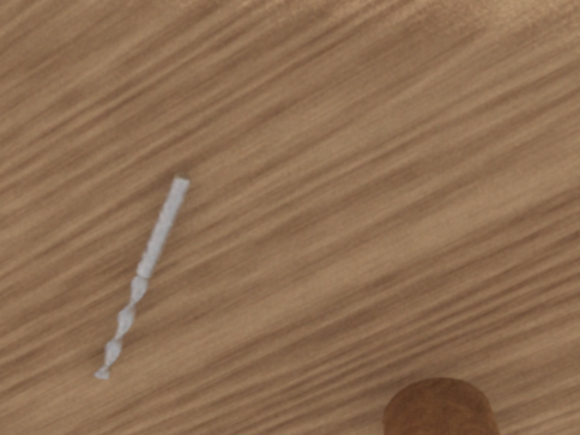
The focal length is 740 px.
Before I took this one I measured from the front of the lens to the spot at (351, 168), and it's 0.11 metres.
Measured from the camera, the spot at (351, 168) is 0.11 metres away.
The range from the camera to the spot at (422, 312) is 0.12 metres.
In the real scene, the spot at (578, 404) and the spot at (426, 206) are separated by 0.05 metres, point to point.
